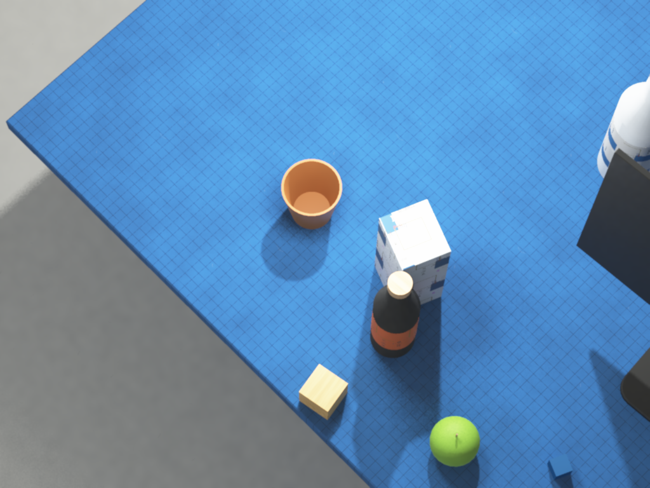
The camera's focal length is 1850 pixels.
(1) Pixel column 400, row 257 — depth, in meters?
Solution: 2.3 m
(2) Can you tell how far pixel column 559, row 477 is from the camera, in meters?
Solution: 2.39 m
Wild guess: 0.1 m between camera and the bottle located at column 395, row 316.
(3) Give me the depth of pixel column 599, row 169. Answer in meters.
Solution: 2.53 m
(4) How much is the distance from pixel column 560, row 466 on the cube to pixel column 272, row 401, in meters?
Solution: 0.85 m
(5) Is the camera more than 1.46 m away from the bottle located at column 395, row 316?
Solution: yes
